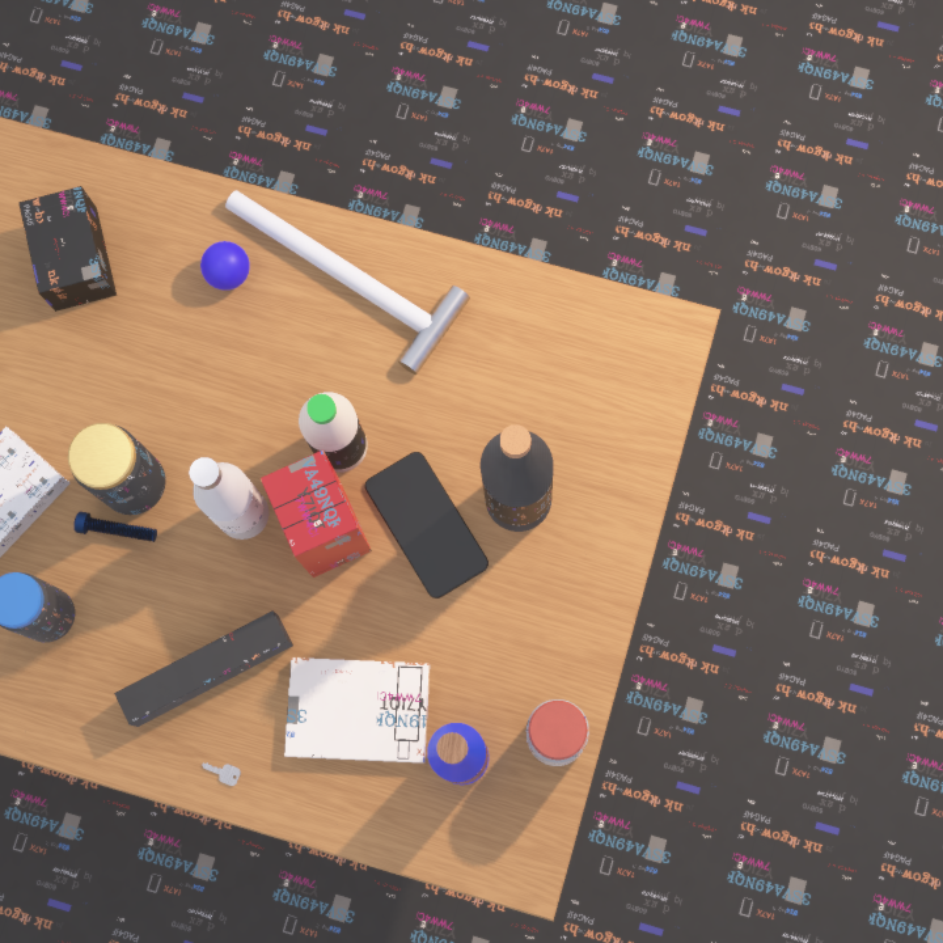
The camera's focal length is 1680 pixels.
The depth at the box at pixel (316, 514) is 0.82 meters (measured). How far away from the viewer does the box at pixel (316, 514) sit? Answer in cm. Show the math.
Depth = 82.0 cm (given)
So the depth is 82.0 cm.
